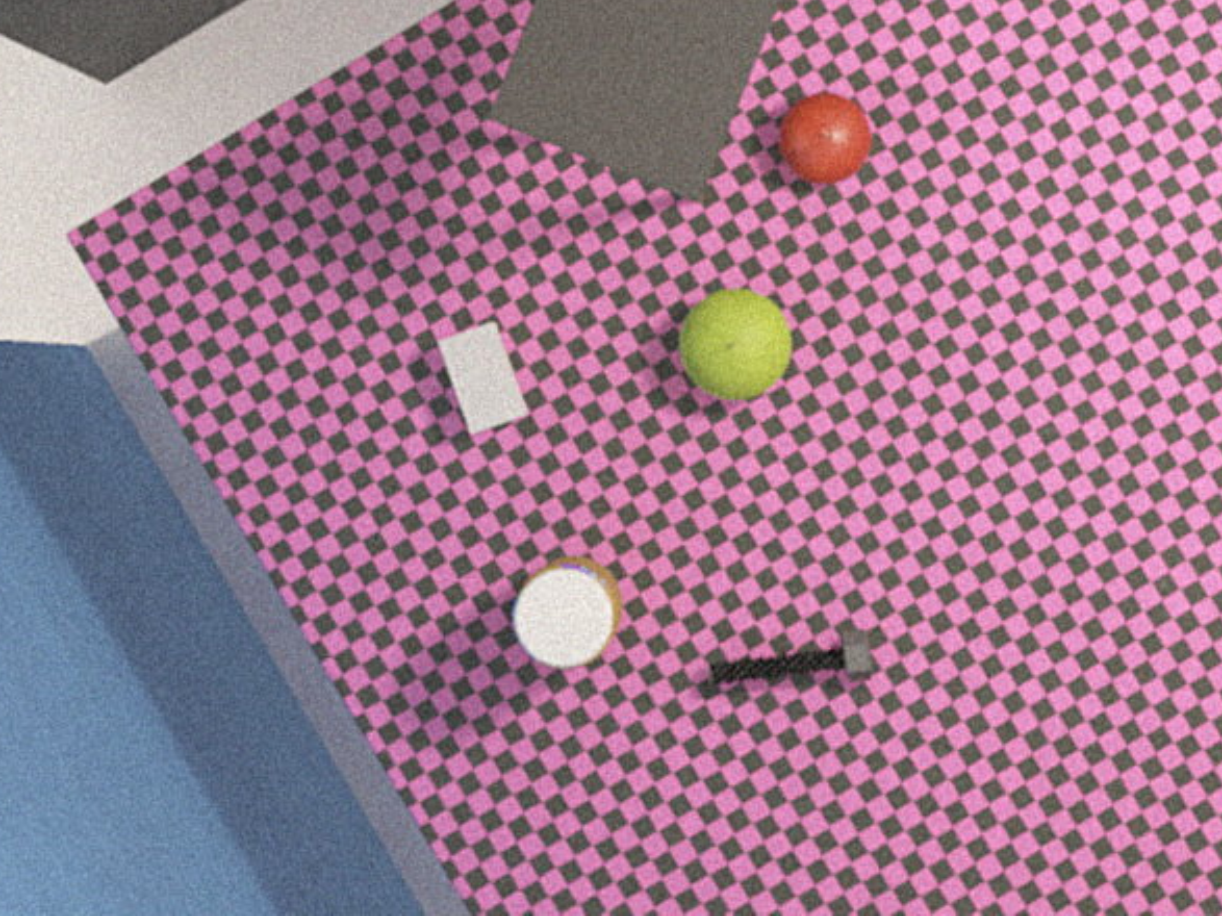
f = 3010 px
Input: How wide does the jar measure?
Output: 8 cm
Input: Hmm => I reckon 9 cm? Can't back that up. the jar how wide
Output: 8 cm
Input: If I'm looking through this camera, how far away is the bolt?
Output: 209 cm
